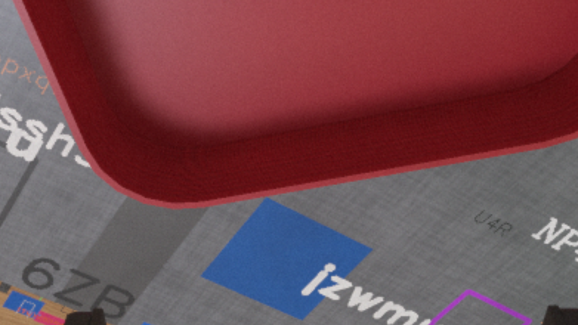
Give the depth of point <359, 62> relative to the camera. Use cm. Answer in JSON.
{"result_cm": 27.3}

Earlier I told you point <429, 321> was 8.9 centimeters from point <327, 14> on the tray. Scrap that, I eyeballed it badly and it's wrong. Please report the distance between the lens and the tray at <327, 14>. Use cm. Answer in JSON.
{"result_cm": 26}

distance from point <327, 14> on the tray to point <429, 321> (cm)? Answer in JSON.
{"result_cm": 18.5}

